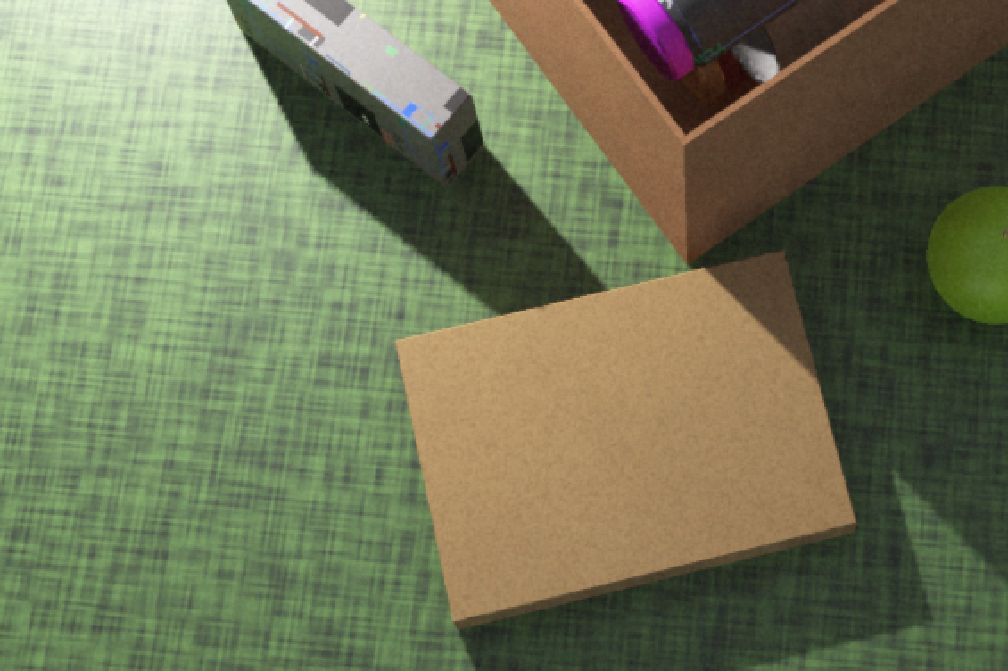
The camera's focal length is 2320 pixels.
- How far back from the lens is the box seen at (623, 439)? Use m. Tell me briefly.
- Depth: 1.38 metres.
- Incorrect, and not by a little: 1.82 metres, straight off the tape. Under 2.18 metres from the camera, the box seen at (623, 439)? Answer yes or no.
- Yes.
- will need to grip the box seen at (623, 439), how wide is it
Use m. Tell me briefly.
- 0.32 metres wide.
